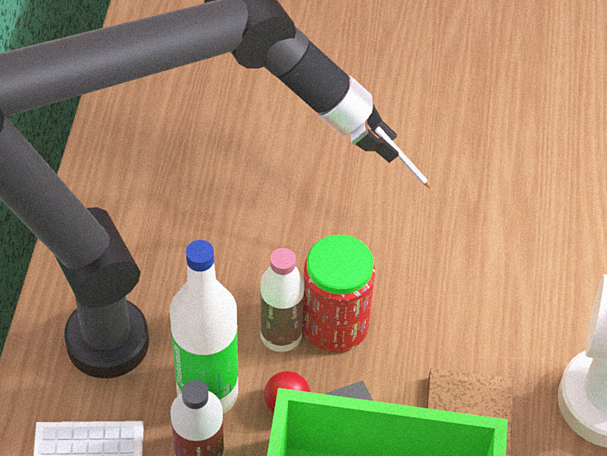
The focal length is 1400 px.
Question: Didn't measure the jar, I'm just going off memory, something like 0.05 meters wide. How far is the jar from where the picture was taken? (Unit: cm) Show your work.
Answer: Real size ~ 8.2 cm
Edge pixels: (303, 292), (372, 294)
Size in pixels = sqrt((372 - 303)**2 + (294 - 292)**2) = 69 px
Depth = focal length * real size / size in pixels = 1400 * 8.2 / 69 = 166.4 cm
